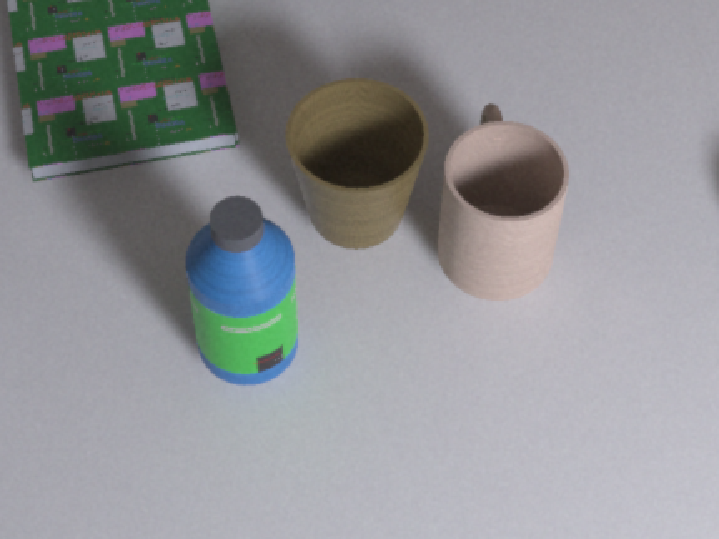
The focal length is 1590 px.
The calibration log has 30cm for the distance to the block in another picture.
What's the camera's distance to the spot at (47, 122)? 107.5cm
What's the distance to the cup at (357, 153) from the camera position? 105.7cm
